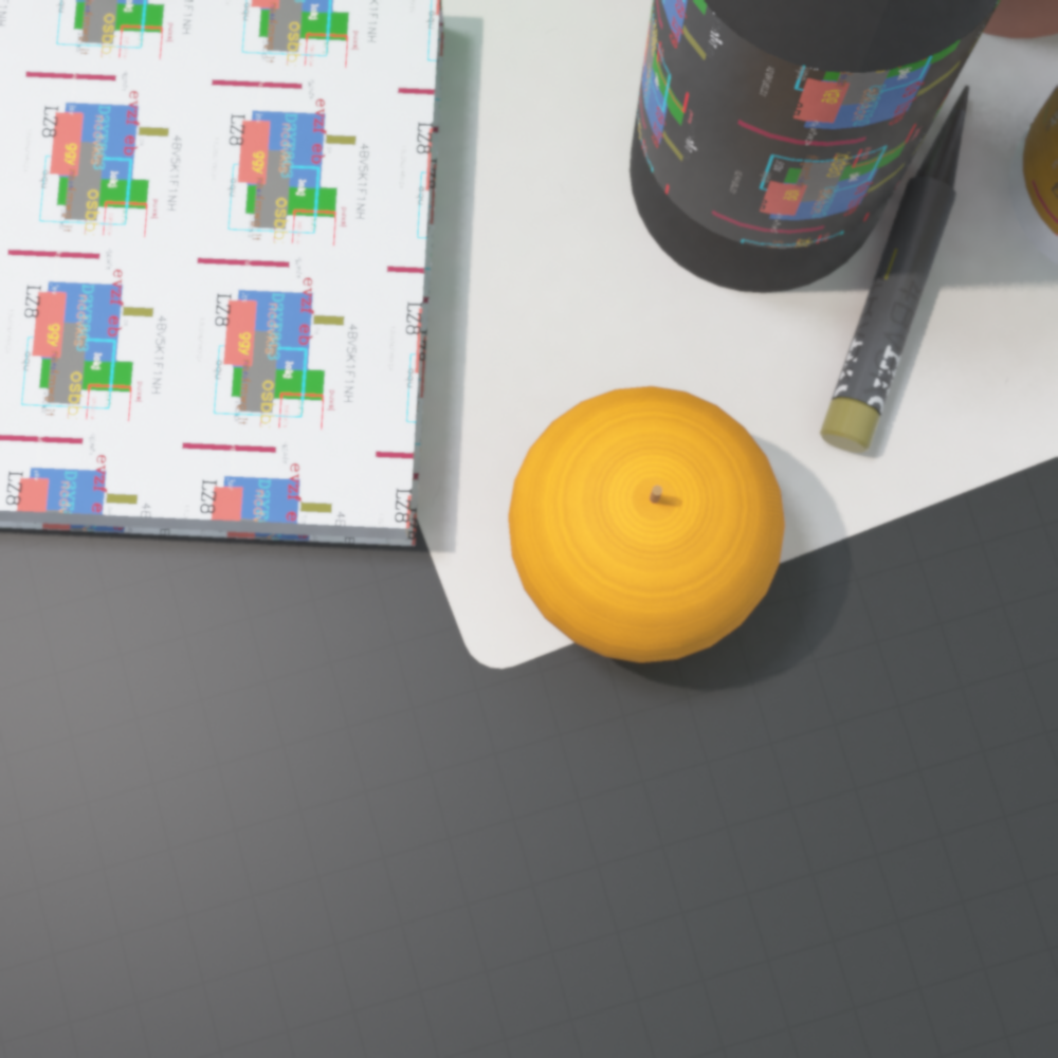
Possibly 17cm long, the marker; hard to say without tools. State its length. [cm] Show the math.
Distance ~ 52.3 cm
Opposite edges: (841, 449), (966, 85)
Apparent size = sqrt((966 - 841)**2 + (449 - 85)**2) = 385 px
Focal length ~ 1830 px
True size = distance * apparent size / focal length = 52.3 * 385 / 1830 = 11.0 cm
